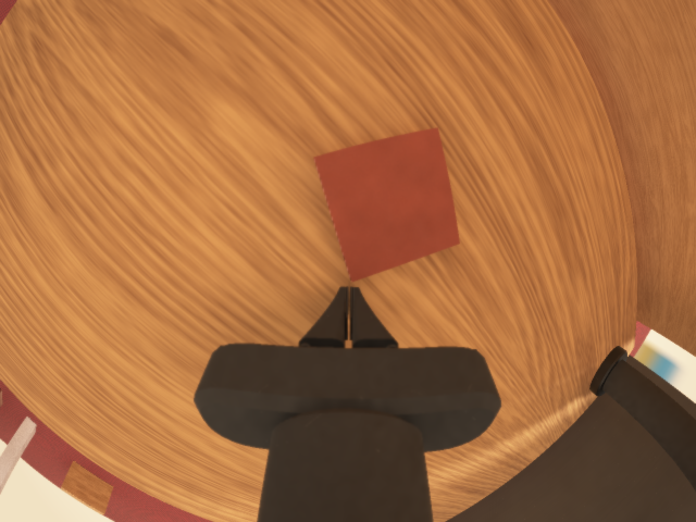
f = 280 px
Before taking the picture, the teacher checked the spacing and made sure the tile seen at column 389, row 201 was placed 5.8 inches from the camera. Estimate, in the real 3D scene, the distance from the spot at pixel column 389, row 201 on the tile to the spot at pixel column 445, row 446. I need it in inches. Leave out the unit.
4.8
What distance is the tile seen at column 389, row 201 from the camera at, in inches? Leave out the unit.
5.8
